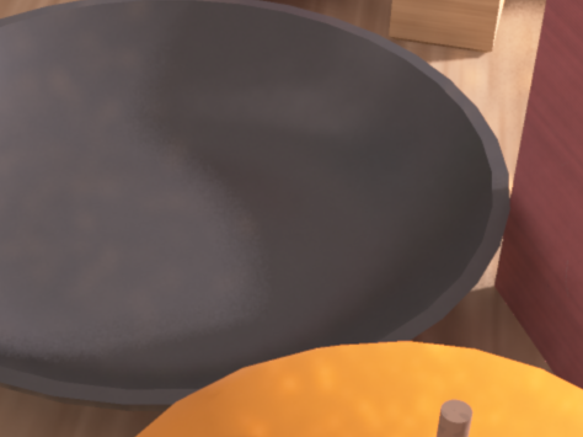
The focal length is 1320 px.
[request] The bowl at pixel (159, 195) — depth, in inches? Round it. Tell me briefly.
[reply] Maybe 10 inches.
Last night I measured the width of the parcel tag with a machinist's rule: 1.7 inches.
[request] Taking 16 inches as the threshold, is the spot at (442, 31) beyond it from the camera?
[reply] No.
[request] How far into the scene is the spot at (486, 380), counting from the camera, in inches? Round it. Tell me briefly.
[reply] The depth is 5 inches.
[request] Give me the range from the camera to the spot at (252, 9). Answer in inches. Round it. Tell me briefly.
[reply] I'd estimate 11 inches.
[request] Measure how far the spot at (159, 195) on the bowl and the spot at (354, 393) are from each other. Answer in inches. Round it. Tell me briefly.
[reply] 6 inches or so.
